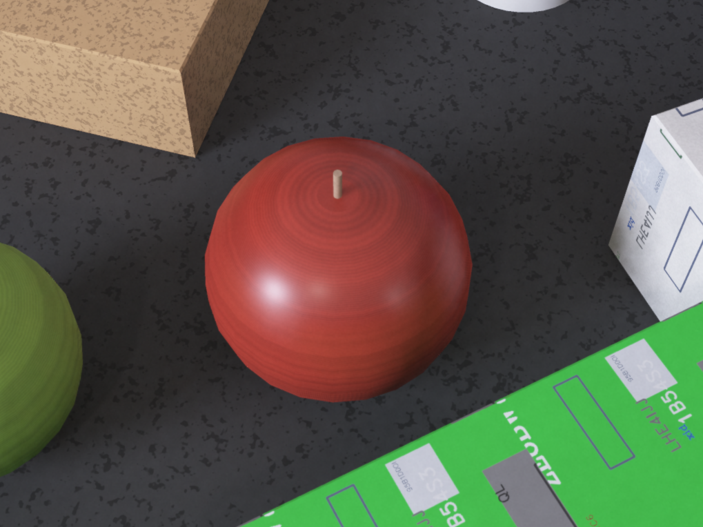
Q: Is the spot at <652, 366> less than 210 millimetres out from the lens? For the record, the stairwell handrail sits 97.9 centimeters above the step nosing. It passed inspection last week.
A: No.
